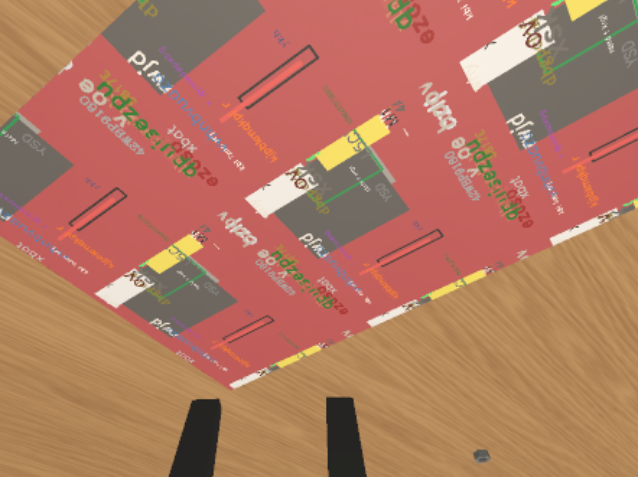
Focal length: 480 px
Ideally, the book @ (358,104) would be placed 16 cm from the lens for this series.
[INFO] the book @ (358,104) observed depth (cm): 14.9
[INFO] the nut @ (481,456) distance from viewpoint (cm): 33
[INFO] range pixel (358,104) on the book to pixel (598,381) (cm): 23.9
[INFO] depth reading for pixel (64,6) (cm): 15
